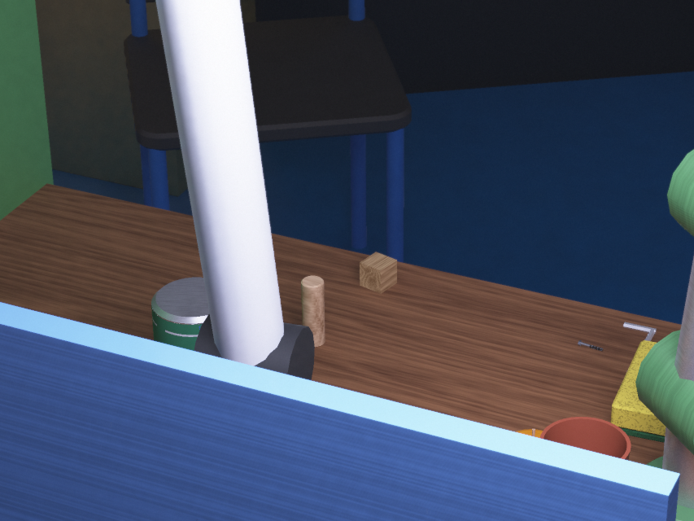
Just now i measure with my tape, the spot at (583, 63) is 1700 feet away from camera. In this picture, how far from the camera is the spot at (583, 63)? I think there's been a mix-up: it looks like 13.7 feet, not 1700 feet.
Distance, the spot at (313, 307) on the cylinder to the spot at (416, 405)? 0.5 feet
